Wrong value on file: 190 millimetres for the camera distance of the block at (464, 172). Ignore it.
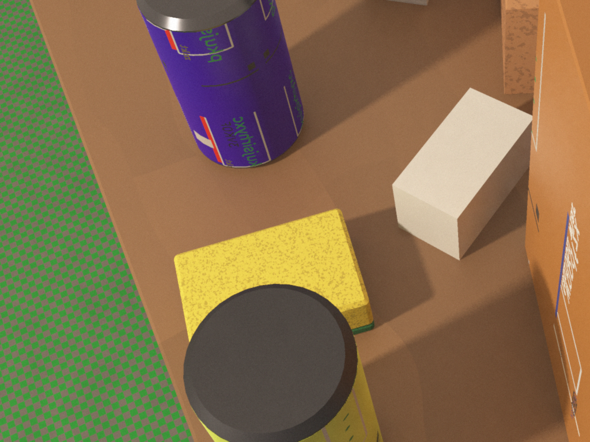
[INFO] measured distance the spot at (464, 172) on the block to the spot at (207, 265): 137 millimetres
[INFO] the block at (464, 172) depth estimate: 484 millimetres
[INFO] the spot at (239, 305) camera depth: 373 millimetres
